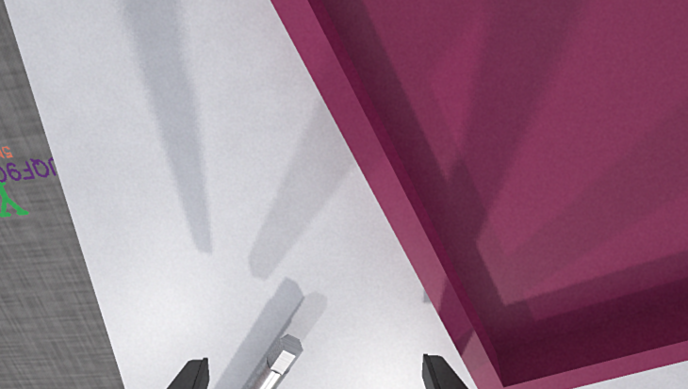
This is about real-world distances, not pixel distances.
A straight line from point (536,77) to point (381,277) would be 7.2 centimeters long.
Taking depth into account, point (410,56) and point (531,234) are 5.9 centimeters apart.
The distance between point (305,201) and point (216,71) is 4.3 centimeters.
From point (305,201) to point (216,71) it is 4.3 centimeters.
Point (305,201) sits 15.3 centimeters from the camera.
